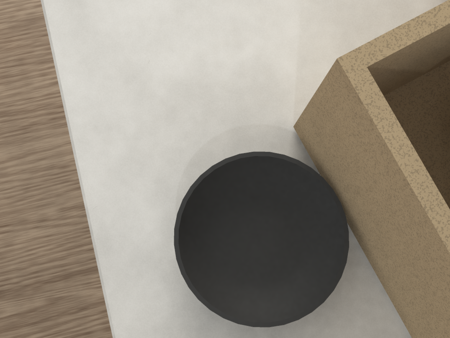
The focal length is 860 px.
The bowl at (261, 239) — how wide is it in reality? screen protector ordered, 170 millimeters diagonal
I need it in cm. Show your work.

Distance from the camera ≈ 54.7 cm
Endpoints: (174, 236), (348, 242)
Span in pixels = √((348 − 174)² + (242 − 236)²) = 174 px
True span = distance from the camera × span in pixels / focal length = 54.7 × 174 / 860 = 11.1 cm
